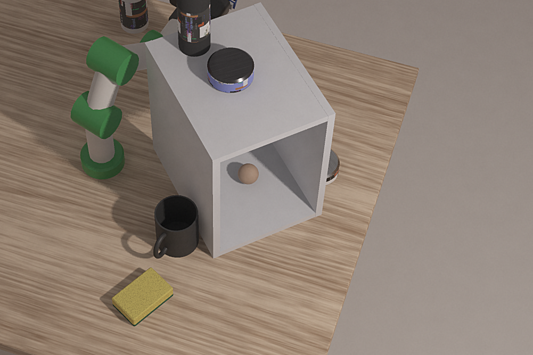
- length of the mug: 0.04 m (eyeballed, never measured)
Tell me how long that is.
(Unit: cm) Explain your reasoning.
Distance from the camera ≈ 217.8 cm
Edge pixels: (176, 195), (176, 257)
Size in the image = 257 − 195 = 62 px
Focal length ≈ 1120 px
Physical size = distance from the camera × size in the image ÷ focal length = 217.8 × 62 ÷ 1120 = 12.1 cm
